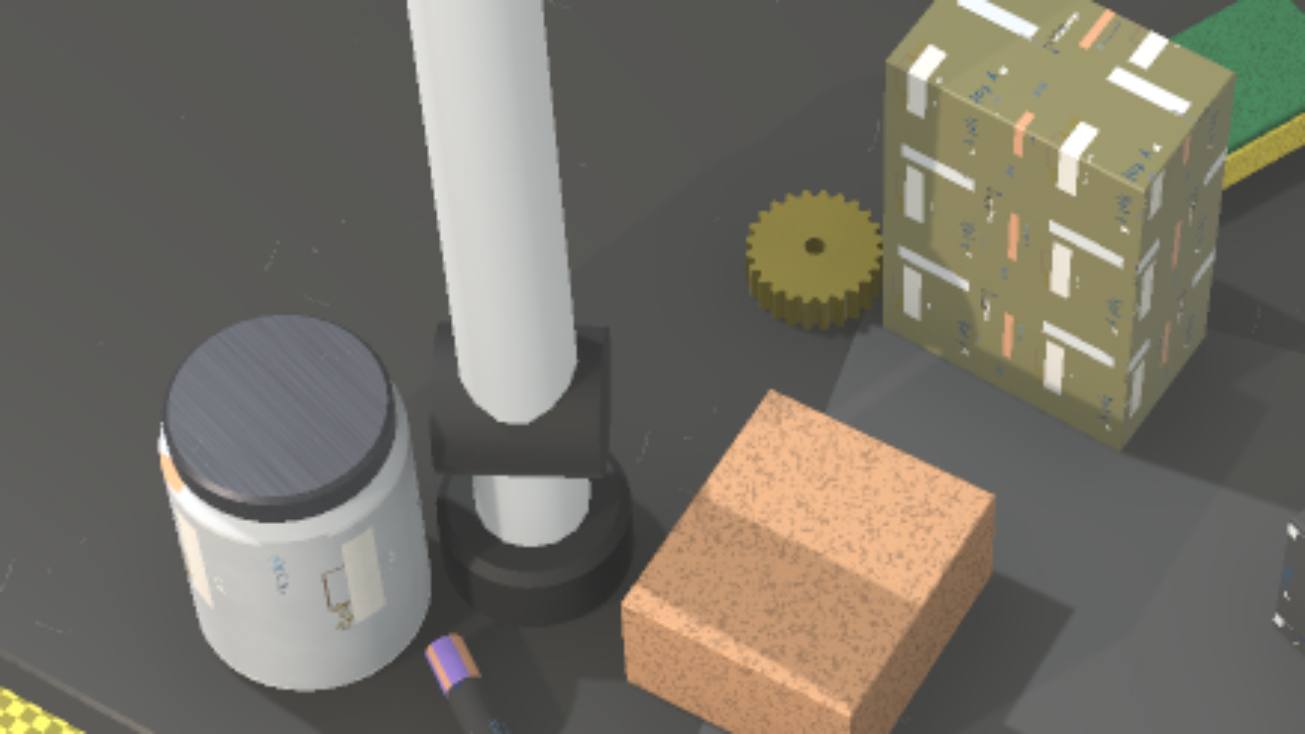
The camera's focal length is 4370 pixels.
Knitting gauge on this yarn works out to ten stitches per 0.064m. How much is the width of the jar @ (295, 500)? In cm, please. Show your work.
Distance from the camera ≈ 148.3 cm
Edges: (177, 525), (413, 478)
Span in the image = sqrt((413 - 177)^2 + (525 - 478)^2) = 241 px
True span = distance from the camera * span in the image / focal length = 148.3 * 241 / 4370 = 8.2 cm
